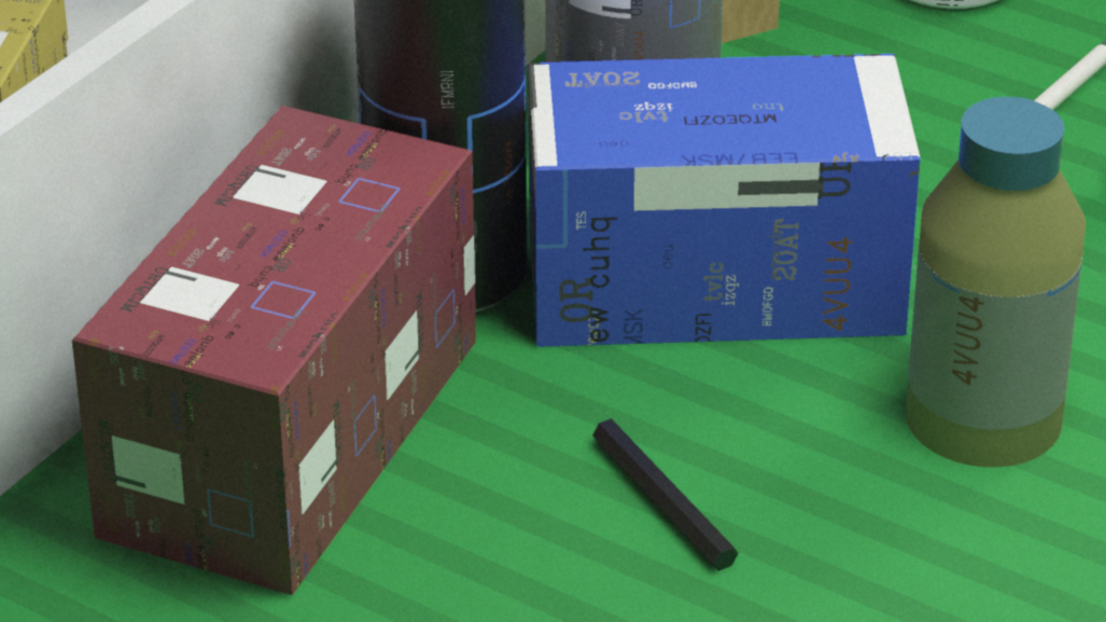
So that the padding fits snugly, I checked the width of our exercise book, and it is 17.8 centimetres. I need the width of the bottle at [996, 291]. For the bottle at [996, 291], the width is 4.8 centimetres.
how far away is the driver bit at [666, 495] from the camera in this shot The driver bit at [666, 495] has a depth from the camera of 93.9 centimetres.
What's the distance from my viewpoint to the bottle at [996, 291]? Seen from the camera, the bottle at [996, 291] lies at a depth of 92.5 centimetres.
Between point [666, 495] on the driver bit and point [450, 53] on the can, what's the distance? The direct distance between point [666, 495] on the driver bit and point [450, 53] on the can works out to 14.9 centimetres.
